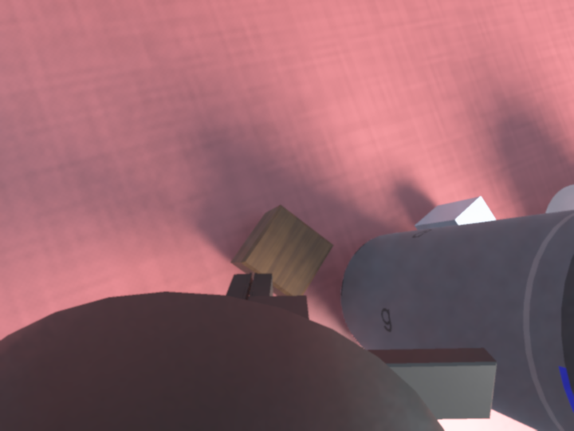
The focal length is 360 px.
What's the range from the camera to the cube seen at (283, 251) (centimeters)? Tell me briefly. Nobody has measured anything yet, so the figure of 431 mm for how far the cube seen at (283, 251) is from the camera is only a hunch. Maybe 14.8 centimeters.
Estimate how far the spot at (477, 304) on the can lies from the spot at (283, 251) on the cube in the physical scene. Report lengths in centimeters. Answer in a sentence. They're about 7.4 centimeters apart.
